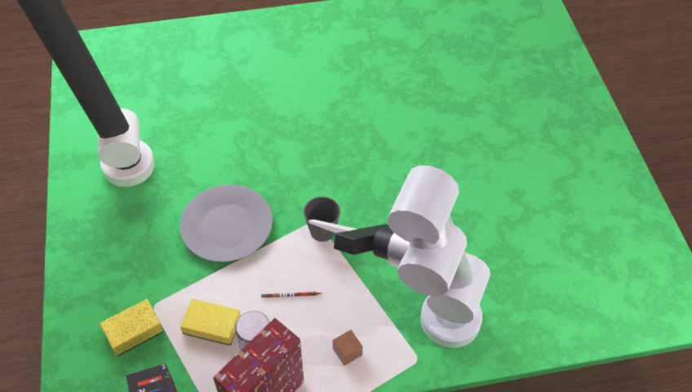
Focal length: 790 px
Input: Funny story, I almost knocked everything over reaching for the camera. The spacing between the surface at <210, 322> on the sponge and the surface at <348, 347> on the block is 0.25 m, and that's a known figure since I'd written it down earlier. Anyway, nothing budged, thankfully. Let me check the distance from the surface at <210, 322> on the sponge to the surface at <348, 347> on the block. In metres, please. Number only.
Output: 0.25
